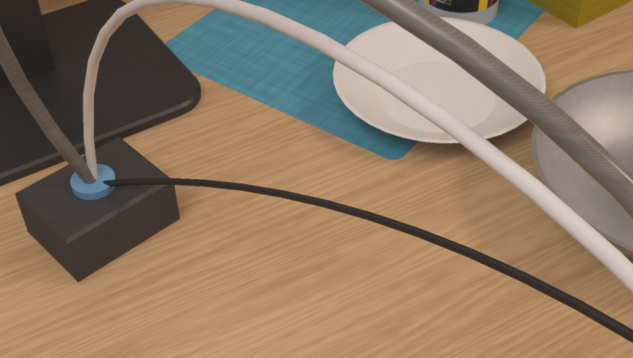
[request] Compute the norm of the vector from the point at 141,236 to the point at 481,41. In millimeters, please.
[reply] 295 mm
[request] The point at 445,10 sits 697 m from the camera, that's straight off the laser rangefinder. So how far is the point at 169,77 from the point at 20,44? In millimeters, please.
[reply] 106 mm
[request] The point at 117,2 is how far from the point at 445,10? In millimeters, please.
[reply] 263 mm
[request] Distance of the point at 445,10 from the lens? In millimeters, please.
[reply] Roughly 697 mm. The 697 m figure must have the wrong number or unit.
